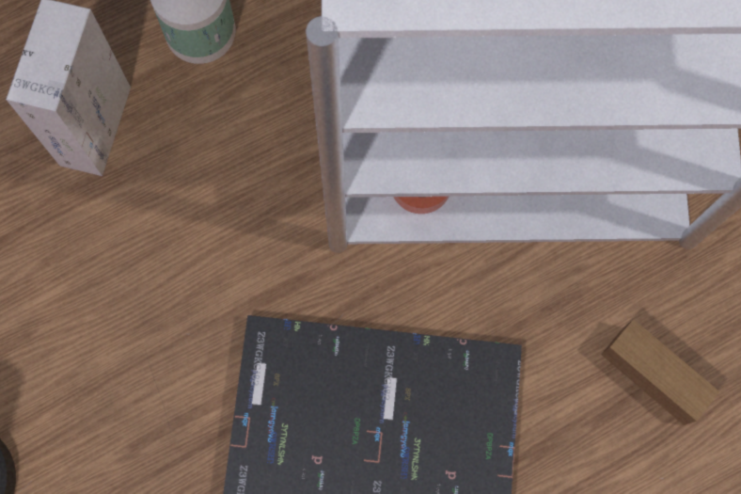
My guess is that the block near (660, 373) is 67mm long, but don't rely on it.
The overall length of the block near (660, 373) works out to 83mm.
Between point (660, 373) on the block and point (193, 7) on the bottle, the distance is 454mm.
